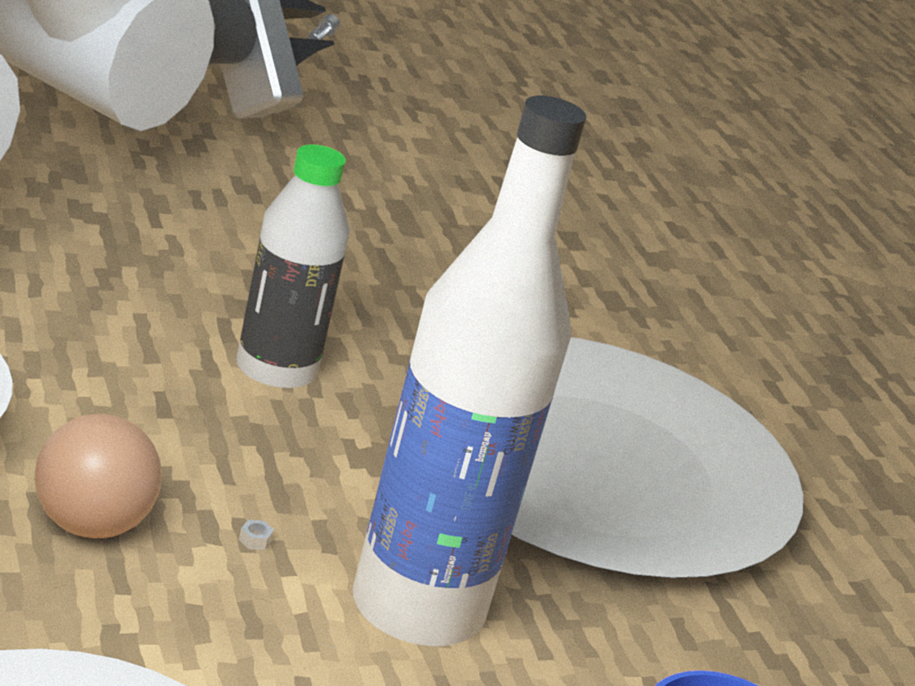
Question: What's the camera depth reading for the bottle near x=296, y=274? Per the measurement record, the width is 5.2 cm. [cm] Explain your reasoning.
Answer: True size = 5.2 cm (your figure)
Opposite edges: (256, 257), (339, 274)
Apparent size = sqrt((339 - 256)^2 + (274 - 257)^2) = 85 px
Focal length ≈ 1770 px
Distance from the camera = focal length * true size / apparent size = 1770 * 5.2 / 85 = 108.3 cm
